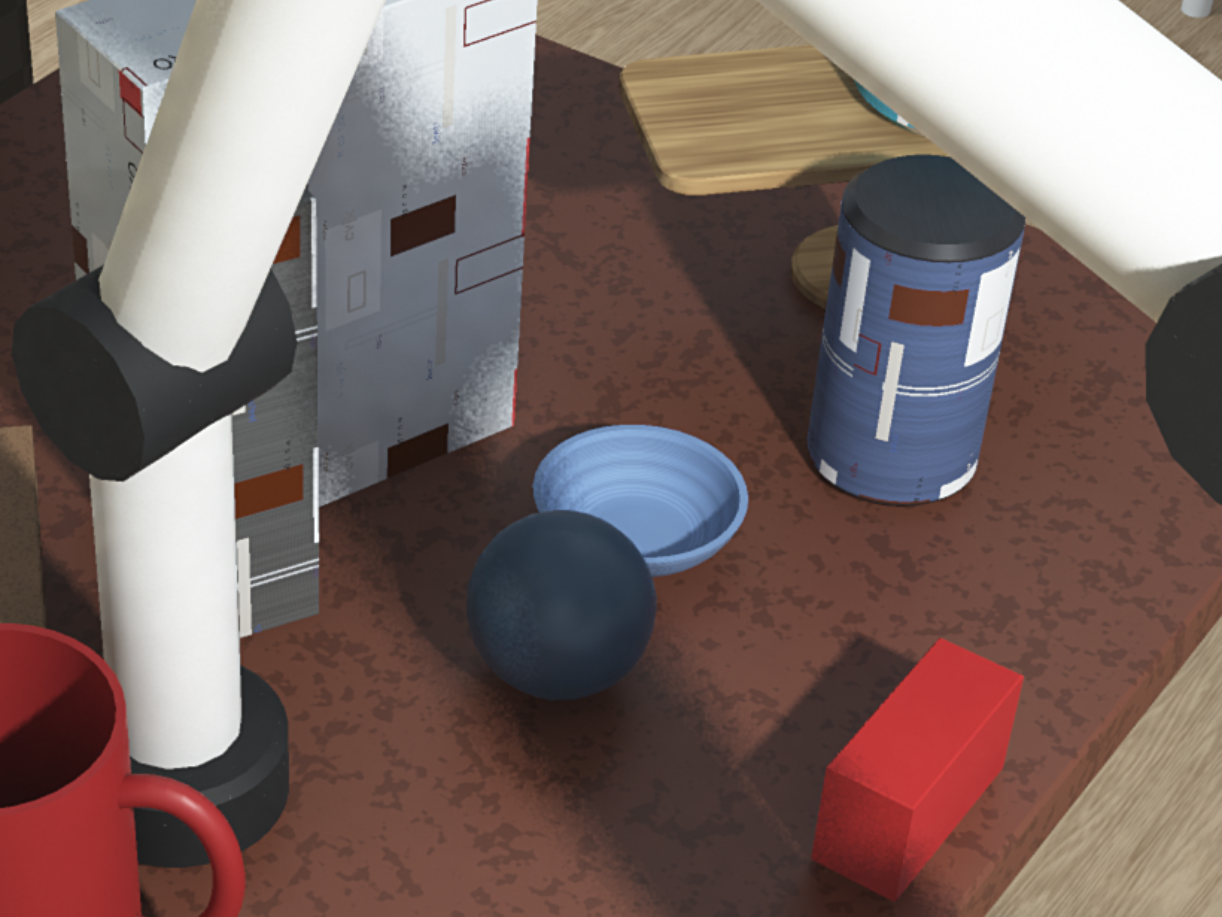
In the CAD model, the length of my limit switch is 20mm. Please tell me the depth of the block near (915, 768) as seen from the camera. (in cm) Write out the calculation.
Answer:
Physical size: about 9.0 cm
Endpoints: (832, 869), (998, 664)
Apparent size = sqrt((998 - 832)^2 + (869 - 664)^2) = 264 px
Focal length: about 2750 px
Distance = focal length * physical size / apparent size = 2750 * 9.0 / 264 = 93.8 cm
